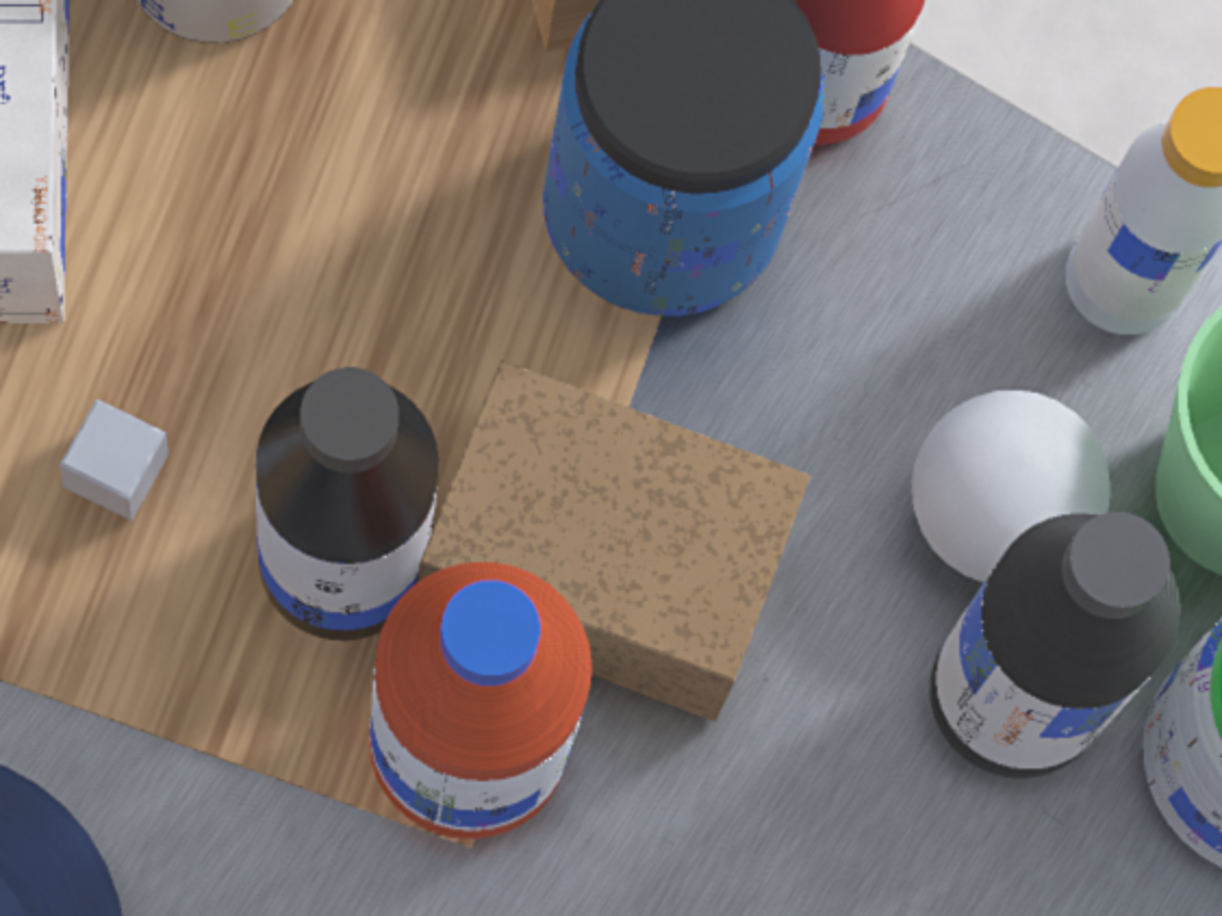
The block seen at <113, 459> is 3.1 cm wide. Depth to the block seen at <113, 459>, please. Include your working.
Physical size ≈ 3.1 cm (given)
Opposite edges: (75, 439), (154, 479)
Apparent size = √((154 - 75)² + (479 - 439)²) = 89 px
Focal length ≈ 3680 px
Depth = focal length · physical size / apparent size = 3680 · 3.1 / 89 = 128.2 cm
